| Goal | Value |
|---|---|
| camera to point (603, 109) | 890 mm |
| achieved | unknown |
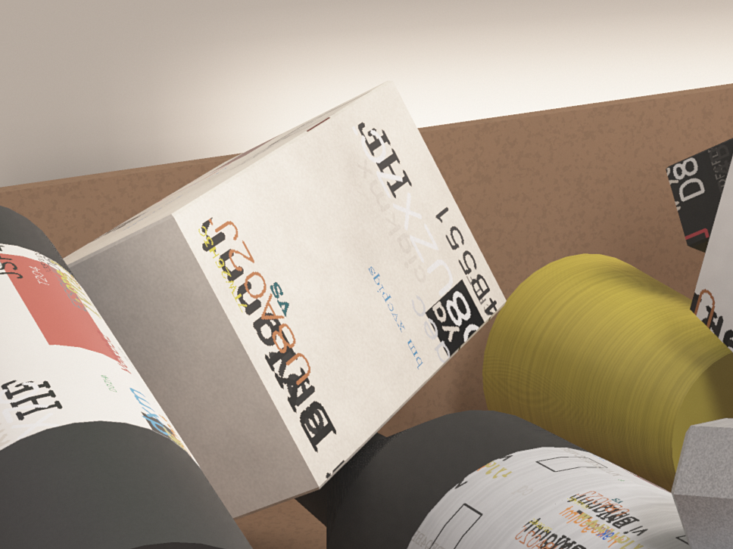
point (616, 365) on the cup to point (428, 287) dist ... 83 mm
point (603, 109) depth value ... 679 mm
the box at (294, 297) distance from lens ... 468 mm
